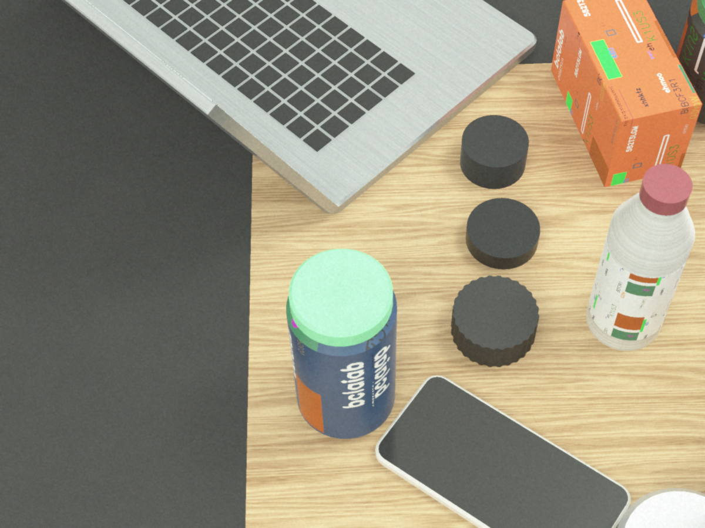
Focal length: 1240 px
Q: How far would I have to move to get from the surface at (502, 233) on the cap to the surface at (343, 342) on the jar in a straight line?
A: 9 inches
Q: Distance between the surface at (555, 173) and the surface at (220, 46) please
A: 11.6 inches
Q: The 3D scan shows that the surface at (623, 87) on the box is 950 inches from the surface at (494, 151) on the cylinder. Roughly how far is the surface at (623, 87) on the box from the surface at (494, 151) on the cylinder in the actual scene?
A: It looks closer to 4.2 inches, so I'd double-check that 950 inches.
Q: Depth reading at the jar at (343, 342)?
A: 28.8 inches
